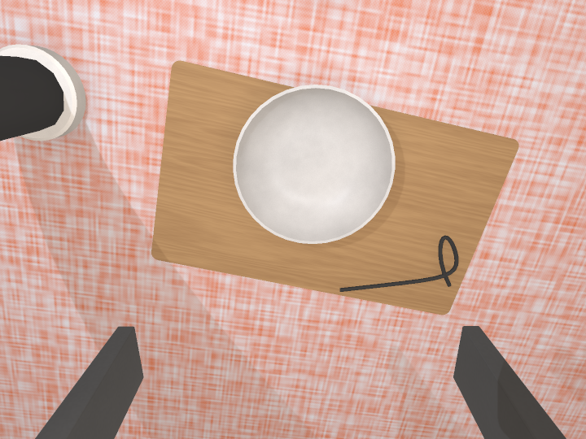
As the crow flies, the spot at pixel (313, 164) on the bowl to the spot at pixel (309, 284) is 149 mm.
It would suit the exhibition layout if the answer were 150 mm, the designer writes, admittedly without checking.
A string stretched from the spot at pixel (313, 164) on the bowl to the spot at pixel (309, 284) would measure 149 mm.
